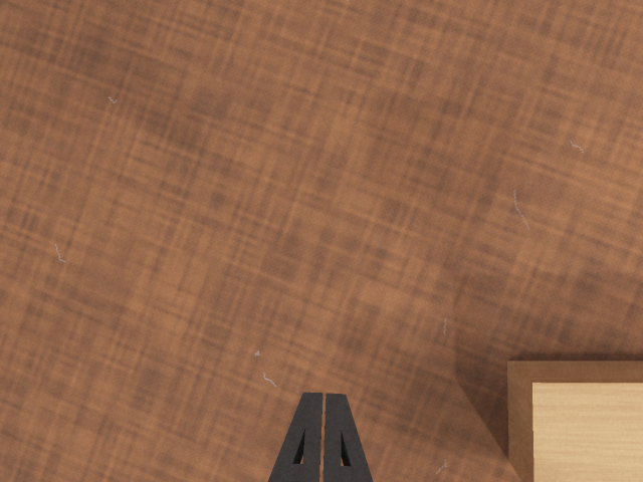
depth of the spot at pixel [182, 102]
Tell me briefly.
Approximately 17 cm.

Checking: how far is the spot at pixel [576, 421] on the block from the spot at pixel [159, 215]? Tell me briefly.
Roughly 15.2 cm.

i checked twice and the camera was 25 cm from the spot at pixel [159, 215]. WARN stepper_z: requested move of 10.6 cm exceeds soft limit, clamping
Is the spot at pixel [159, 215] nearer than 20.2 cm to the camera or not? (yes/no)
no

